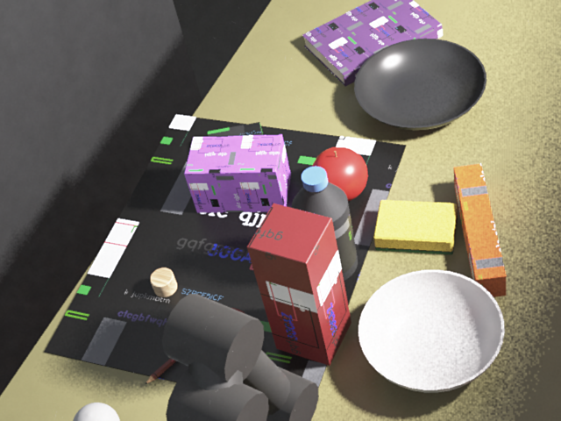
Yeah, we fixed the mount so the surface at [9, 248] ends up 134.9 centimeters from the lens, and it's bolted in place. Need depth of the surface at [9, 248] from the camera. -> The depth of the surface at [9, 248] is 134.9 centimeters.
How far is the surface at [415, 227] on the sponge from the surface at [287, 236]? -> Measured point to point, the surface at [415, 227] on the sponge and the surface at [287, 236] are 20.5 centimeters apart.
